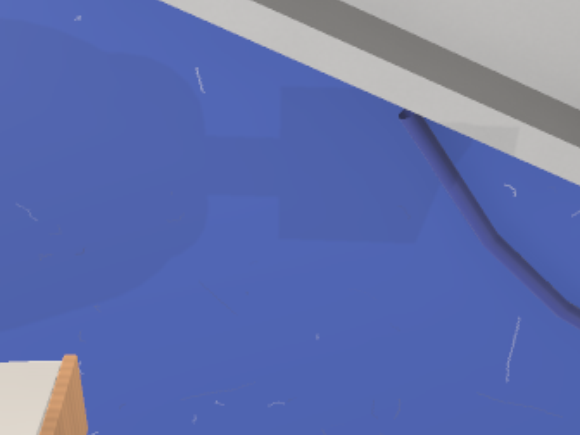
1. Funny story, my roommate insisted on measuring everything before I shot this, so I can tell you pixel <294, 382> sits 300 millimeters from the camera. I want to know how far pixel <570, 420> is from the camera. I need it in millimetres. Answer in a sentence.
That's 298 millimeters.
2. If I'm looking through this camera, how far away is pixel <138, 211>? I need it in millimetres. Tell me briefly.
266 millimeters from the camera.
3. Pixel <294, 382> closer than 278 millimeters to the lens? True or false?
false
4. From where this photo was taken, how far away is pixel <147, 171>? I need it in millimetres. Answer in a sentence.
That's 257 millimeters.
